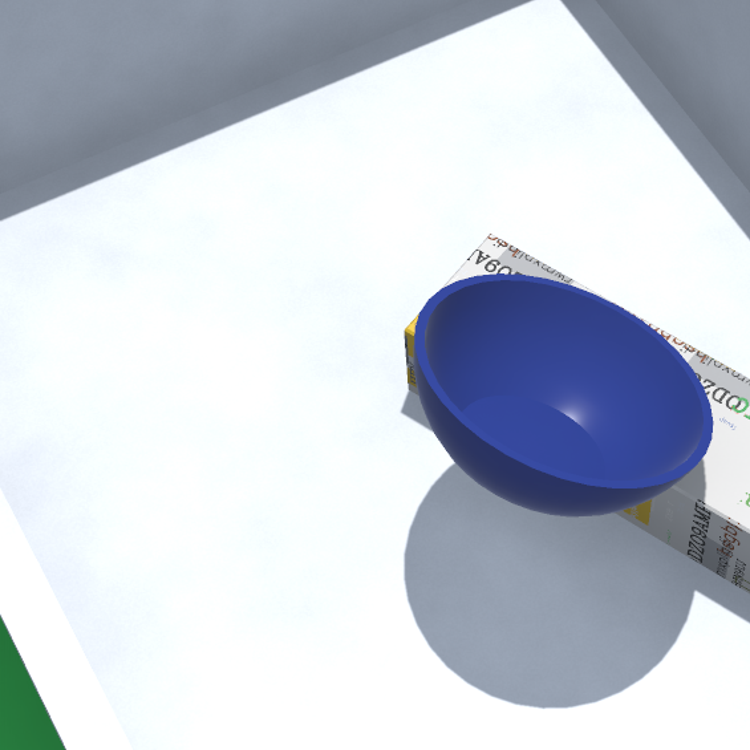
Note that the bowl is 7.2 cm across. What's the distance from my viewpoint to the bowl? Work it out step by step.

True size = 7.2 cm (your figure)
Endpoints: (414, 329), (692, 468)
Size in pixels = √((692 − 414)² + (468 − 329)²) = 311 px
Focal length ≈ 1970 px
Distance from the camera = focal length × true size ÷ size in pixels = 1970 × 7.2 ÷ 311 = 45.6 cm
